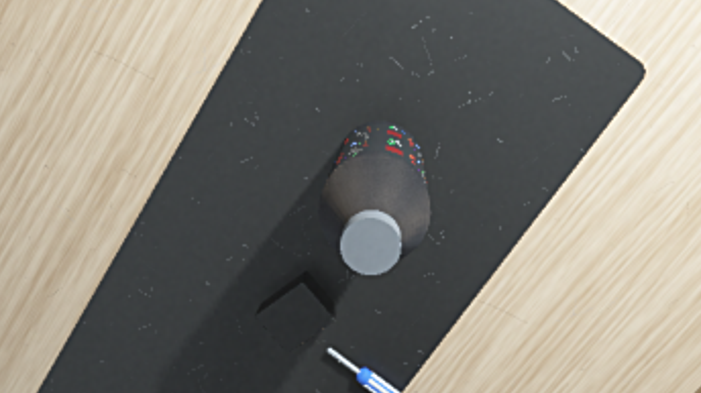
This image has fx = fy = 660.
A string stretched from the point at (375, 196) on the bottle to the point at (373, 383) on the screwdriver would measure 250 mm.
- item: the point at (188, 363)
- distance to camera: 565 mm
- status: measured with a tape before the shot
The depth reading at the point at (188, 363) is 565 mm.
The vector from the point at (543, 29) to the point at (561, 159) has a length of 98 mm.
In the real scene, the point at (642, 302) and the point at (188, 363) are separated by 382 mm, point to point.
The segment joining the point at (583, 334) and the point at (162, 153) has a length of 370 mm.
